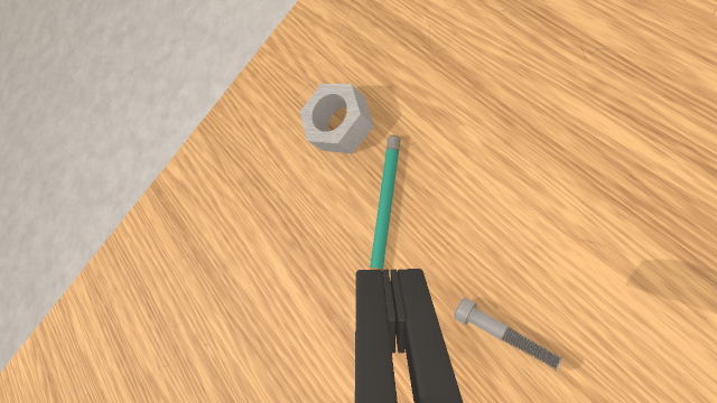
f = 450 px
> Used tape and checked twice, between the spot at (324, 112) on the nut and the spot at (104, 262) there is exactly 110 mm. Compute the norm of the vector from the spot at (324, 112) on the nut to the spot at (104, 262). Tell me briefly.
It comes to 110 mm.
